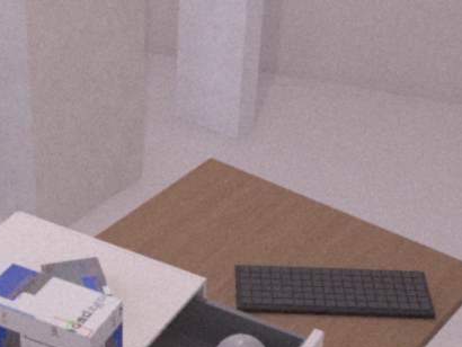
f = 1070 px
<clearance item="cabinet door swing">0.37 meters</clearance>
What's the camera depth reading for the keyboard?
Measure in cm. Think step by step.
Physical size ≈ 35.5 cm
Endpoints: (236, 288), (430, 295)
Size in the image = √((430 - 236)² + (295 - 288)²) = 194 px
Depth = focal length · physical size / size in the image = 1070 · 35.5 / 194 = 195.8 cm
